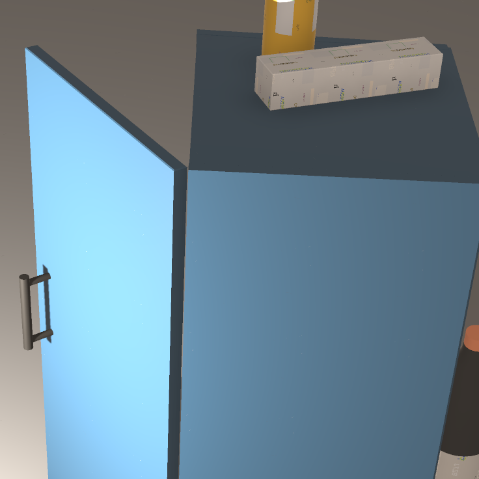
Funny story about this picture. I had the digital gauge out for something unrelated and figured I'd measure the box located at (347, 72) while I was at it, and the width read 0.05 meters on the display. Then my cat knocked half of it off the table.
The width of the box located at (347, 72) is 0.05 meters.
